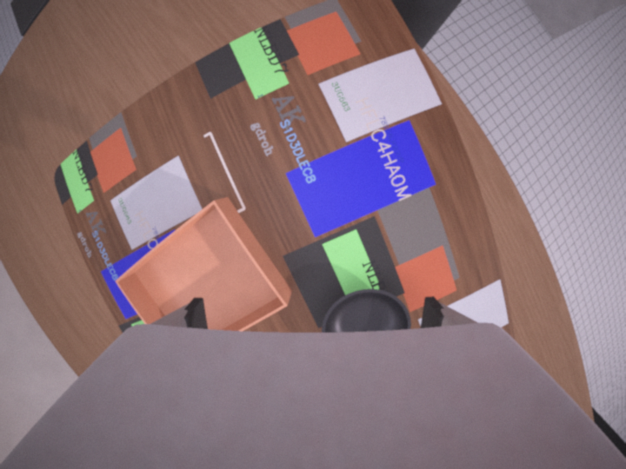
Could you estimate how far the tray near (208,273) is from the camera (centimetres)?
28.1 cm.
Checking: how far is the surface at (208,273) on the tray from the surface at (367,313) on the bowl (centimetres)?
15.6 cm.
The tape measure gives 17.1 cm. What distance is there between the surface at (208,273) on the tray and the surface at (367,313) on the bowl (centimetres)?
17.1 cm.
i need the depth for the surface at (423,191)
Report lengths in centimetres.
28.6 cm.
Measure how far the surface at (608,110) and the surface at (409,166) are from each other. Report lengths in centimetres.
169 cm.
